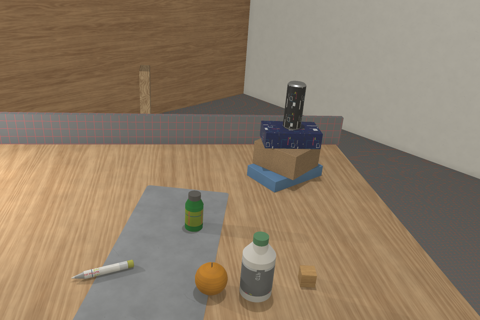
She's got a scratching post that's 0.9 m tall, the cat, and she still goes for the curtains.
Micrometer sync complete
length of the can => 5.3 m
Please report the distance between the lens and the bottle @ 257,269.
0.832 m
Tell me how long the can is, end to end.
That 5.3 m doesn't fit this picture. I'd estimate 0.139 m.
